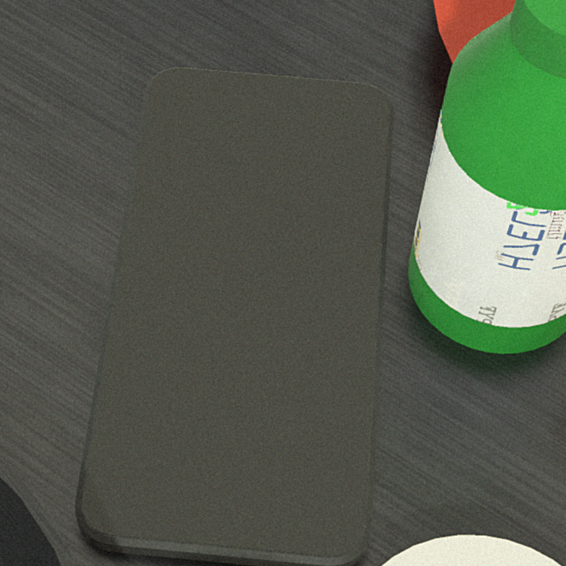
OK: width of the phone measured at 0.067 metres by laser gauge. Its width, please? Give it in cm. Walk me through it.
Actual size ≈ 6.7 cm (your figure)
So the width is 6.7 cm.
